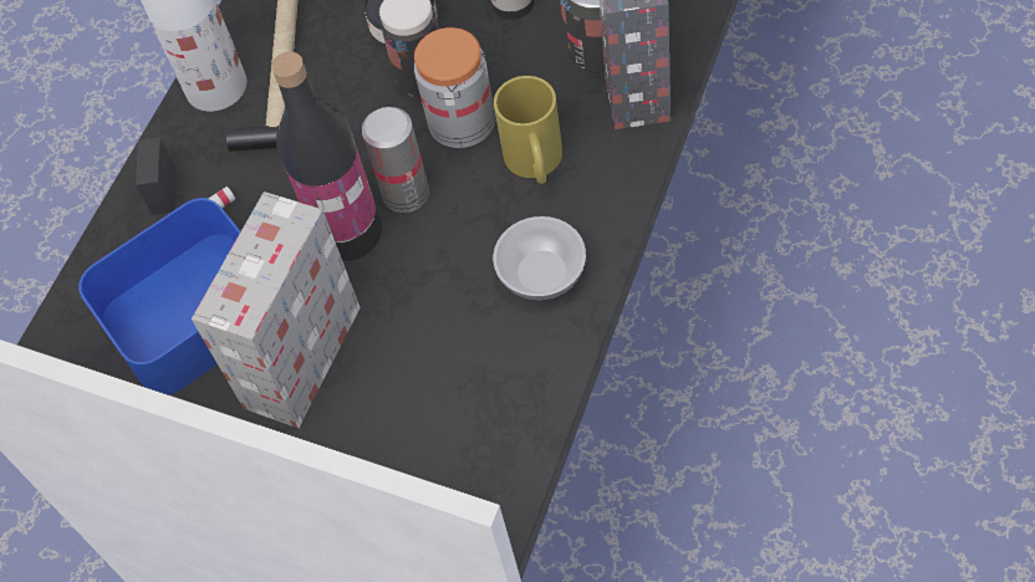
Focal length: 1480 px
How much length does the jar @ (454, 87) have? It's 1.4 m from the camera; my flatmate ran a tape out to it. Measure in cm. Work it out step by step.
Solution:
Depth = 140.0 cm (your figure)
Edges: (440, 29), (470, 146)
Size in the image = sqrt((470 - 440)^2 + (146 - 29)^2) = 121 px
Real size = depth * size in the image / focal length = 140.0 * 121 / 1480 = 11.4 cm
